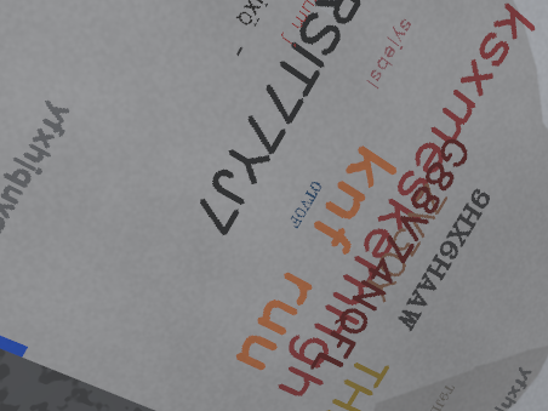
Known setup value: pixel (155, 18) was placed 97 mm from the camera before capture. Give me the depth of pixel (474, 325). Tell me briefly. 127 mm.
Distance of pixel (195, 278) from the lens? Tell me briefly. The depth is 107 mm.
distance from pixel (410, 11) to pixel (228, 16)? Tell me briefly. It comes to 31 mm.
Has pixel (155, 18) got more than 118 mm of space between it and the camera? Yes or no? No
